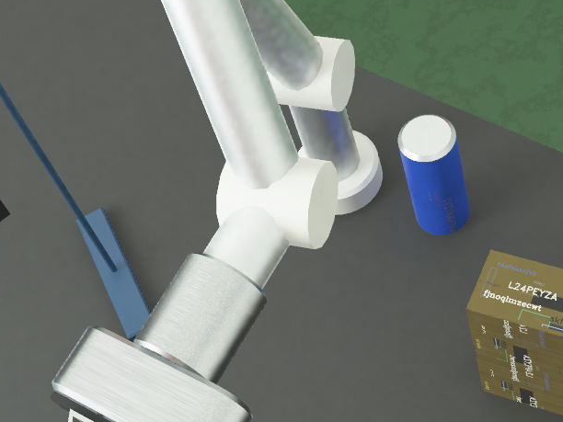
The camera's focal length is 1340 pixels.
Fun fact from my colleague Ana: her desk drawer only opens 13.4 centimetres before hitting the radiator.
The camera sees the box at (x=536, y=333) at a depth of 105.8 centimetres.
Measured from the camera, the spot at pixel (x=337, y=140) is 126.8 centimetres away.
